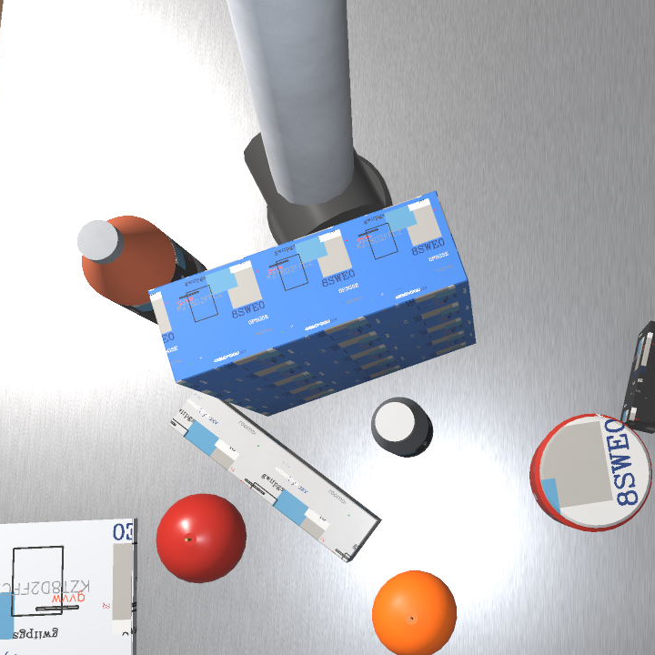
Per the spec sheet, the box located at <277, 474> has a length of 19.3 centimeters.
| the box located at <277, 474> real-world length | 19.3 centimeters |
